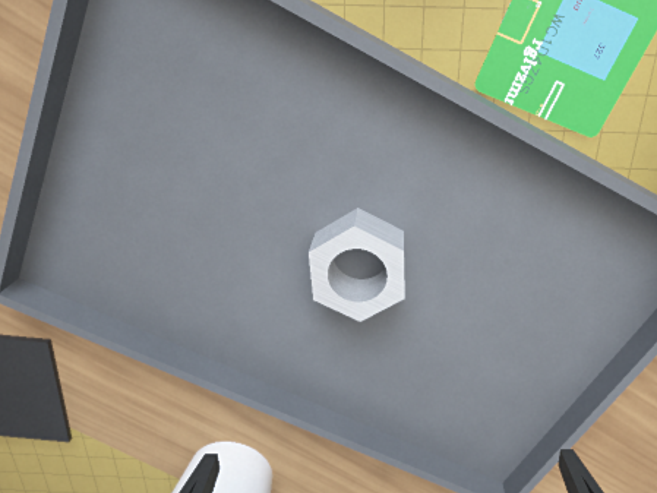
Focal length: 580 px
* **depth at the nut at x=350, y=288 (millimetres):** 252
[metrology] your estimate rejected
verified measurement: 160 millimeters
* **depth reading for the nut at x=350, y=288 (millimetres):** 160
